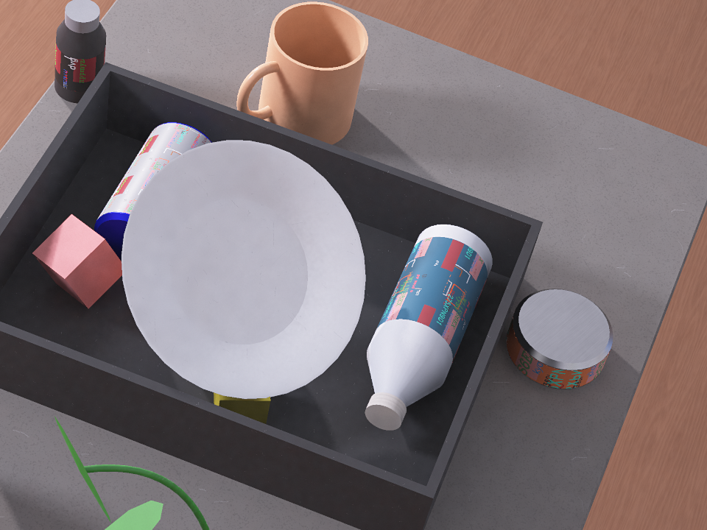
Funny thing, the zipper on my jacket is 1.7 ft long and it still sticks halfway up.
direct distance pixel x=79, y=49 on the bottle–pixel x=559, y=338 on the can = 1.6 ft
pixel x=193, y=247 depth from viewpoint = 4.8 ft
